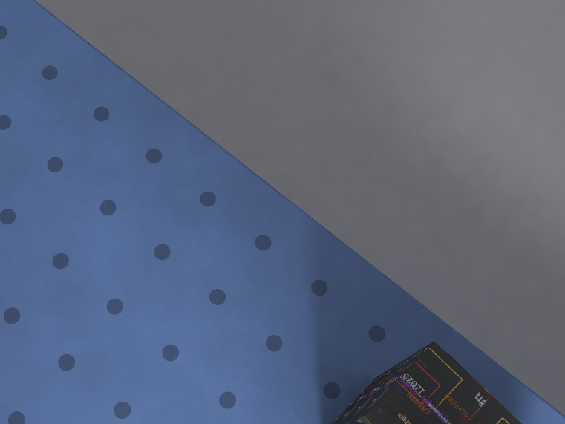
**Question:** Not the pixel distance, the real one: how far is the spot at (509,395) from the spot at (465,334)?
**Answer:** 0.738 m

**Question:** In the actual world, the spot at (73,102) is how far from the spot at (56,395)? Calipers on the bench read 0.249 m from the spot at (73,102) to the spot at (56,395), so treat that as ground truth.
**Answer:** 0.249 m

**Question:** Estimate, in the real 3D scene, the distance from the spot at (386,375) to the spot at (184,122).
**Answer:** 0.282 m

